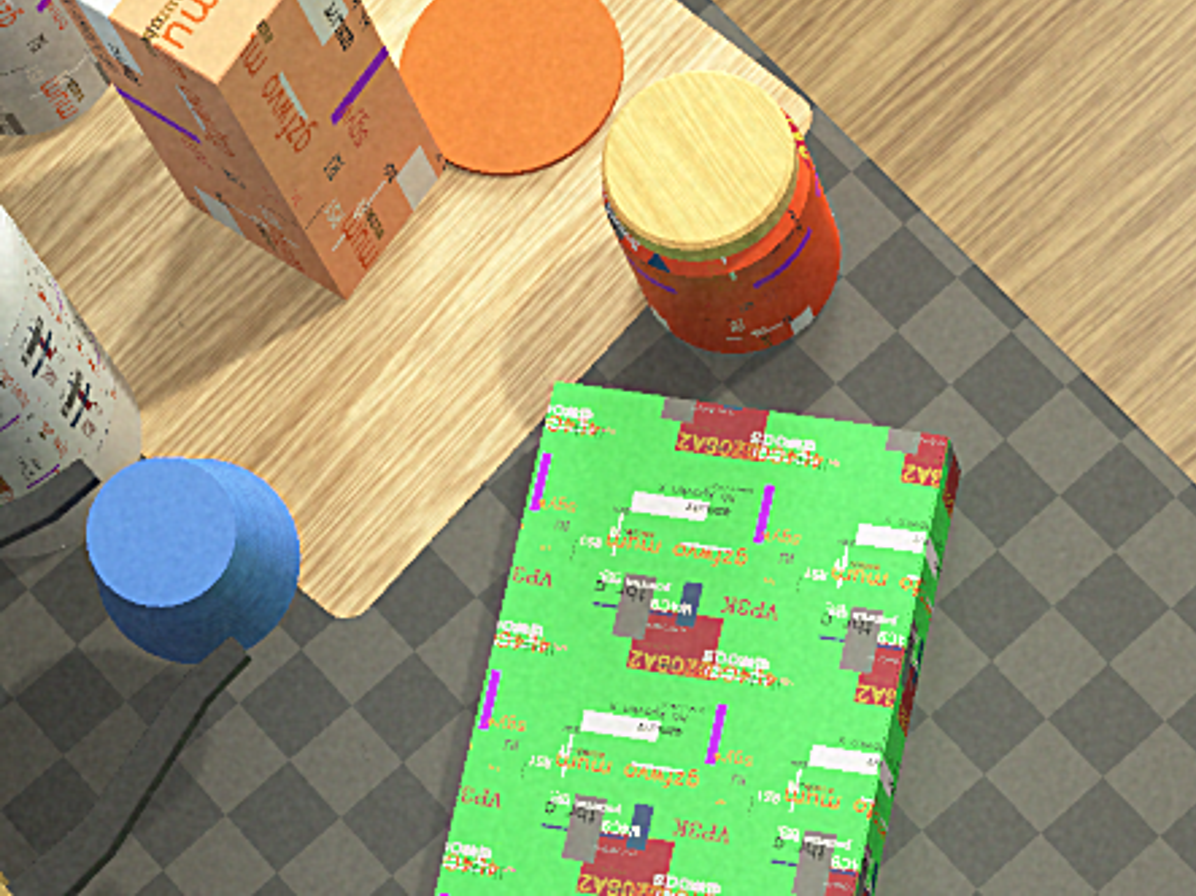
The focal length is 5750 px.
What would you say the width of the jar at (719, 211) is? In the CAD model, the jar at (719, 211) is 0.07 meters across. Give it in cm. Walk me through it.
Actual size ≈ 7.0 cm (as stated)
There's nothing to calculate: the width is 7.0 cm.
